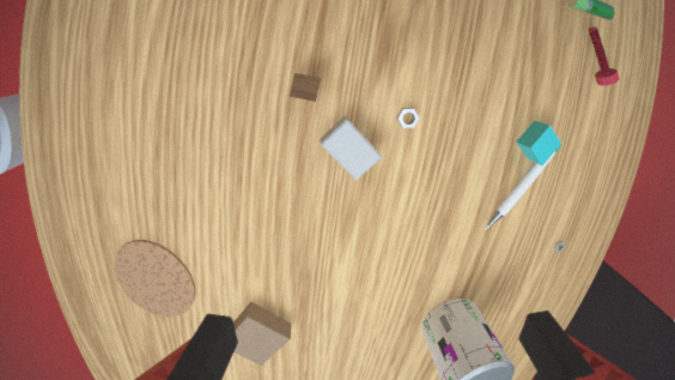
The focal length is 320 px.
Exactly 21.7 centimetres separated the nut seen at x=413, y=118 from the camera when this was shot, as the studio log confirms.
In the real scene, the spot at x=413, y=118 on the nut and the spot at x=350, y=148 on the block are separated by 5.3 centimetres, point to point.
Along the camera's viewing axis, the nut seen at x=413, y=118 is 21.7 centimetres out.
